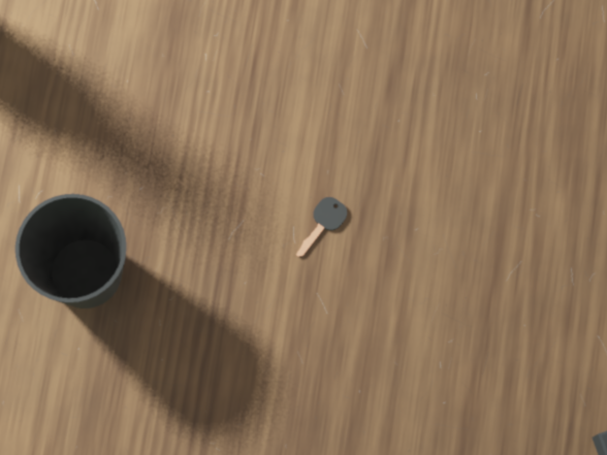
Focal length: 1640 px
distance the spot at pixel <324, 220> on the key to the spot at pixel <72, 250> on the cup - 0.21 m
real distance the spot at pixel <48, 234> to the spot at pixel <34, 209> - 0.05 m
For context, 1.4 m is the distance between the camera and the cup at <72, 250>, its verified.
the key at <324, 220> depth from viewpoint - 1.41 m
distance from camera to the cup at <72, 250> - 1.4 m
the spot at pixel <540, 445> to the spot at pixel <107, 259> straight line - 0.4 m
